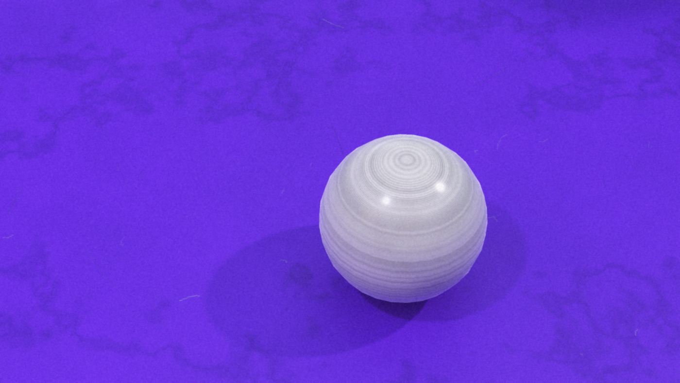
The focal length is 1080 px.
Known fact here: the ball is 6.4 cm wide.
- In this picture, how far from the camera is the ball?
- 39.6 cm
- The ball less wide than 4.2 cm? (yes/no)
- no
